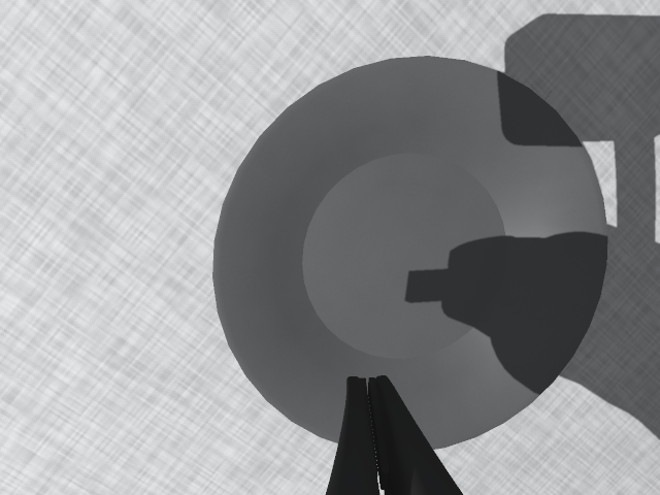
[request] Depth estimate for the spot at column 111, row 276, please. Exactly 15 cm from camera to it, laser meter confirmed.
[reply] 15 cm from the camera.
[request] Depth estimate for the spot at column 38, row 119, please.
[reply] It's 13.9 cm away.
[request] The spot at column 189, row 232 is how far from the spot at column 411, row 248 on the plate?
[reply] I get 6.7 cm.
